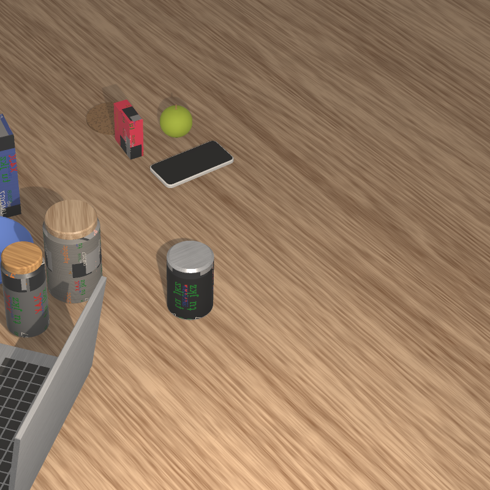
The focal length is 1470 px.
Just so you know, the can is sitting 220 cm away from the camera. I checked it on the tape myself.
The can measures 7 cm across.
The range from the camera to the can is 220 cm.
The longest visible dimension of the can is 12 cm.
